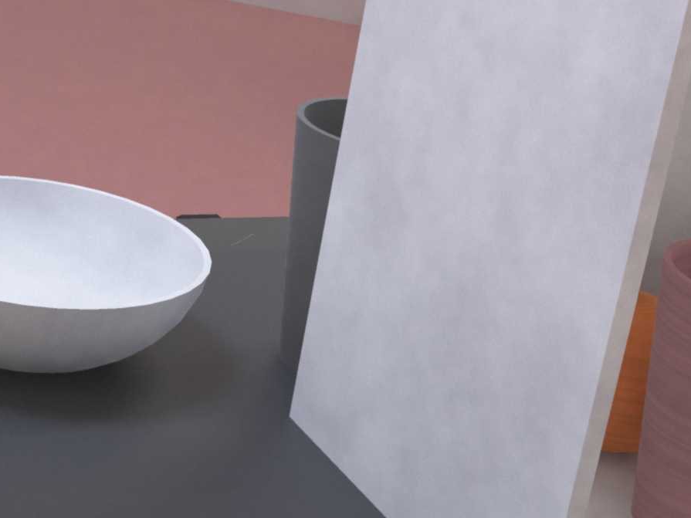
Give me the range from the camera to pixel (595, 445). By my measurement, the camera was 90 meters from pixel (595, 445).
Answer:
I think there's been a mix-up: it looks like 0.701 meters, not 90 meters.
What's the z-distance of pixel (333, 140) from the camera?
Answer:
0.876 meters.
